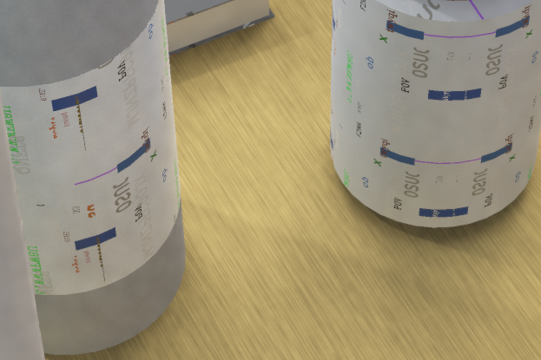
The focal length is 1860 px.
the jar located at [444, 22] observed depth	64 cm
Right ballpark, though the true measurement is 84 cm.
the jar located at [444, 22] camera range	84 cm
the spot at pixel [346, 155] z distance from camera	95.8 cm
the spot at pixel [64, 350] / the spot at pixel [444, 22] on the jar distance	25.3 cm
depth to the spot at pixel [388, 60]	87.2 cm
